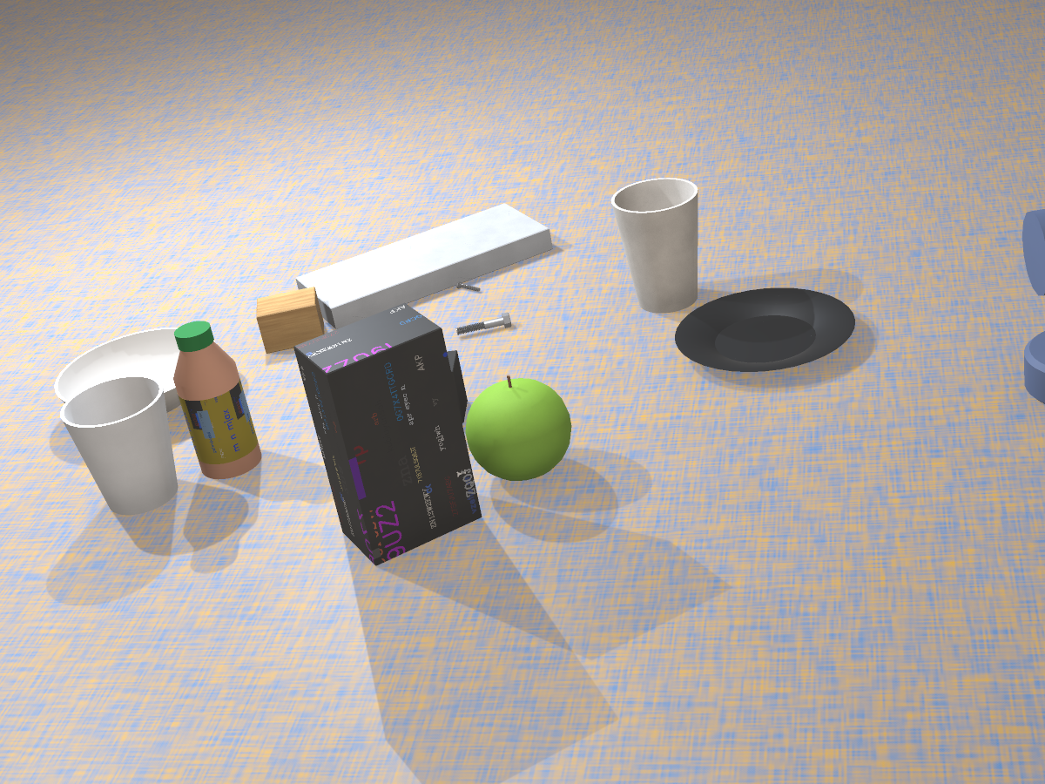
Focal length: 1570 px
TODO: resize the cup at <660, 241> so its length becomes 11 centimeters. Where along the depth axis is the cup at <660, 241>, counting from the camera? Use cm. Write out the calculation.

True span ≈ 12.5 cm
Edge pixels: (654, 179), (654, 312)
Apparent span = 312 − 179 = 133 px
Depth = focal length × true span ÷ apparent span = 1570 × 12.5 ÷ 133 = 147.6 cm
